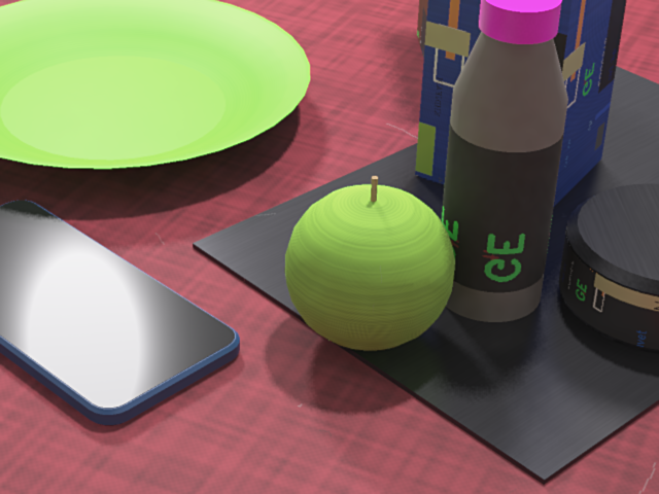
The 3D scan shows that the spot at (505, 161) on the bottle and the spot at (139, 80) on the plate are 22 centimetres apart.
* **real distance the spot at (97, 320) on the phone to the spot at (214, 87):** 17.3 centimetres.
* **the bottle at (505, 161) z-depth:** 43.2 centimetres.
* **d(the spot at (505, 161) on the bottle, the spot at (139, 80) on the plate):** 22 centimetres.
